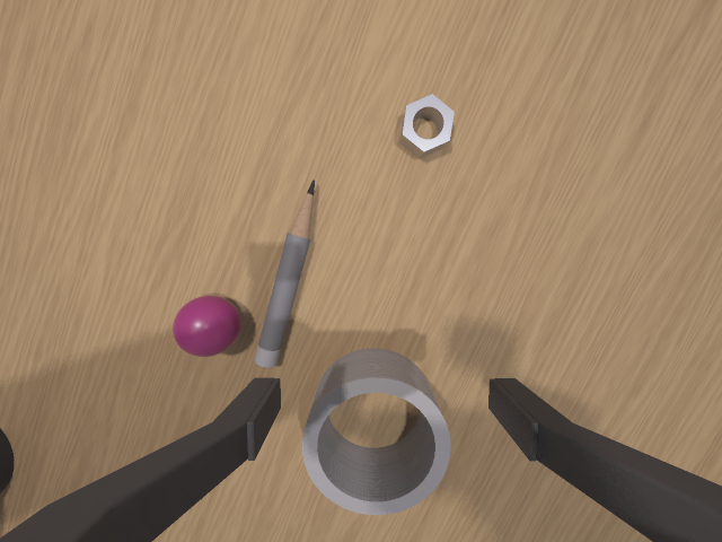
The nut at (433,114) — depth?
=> 193 mm
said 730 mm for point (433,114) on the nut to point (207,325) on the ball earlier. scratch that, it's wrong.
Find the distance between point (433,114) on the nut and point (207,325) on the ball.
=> 208 mm
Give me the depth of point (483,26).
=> 195 mm
